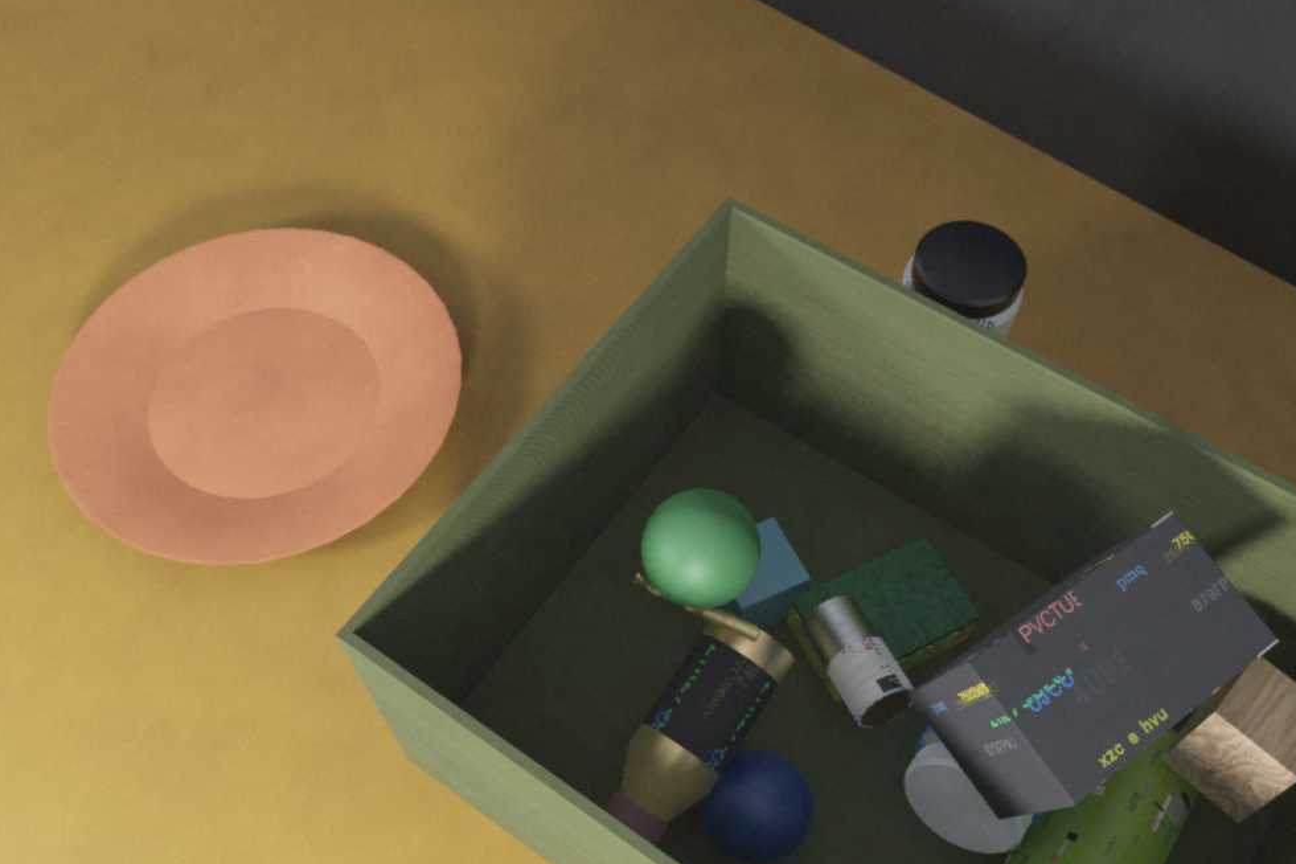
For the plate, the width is 25.2 cm.
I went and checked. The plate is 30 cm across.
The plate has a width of 30 cm.
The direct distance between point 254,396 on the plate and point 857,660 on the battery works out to 49.5 cm.
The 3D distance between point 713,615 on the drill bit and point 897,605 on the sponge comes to 15.5 cm.
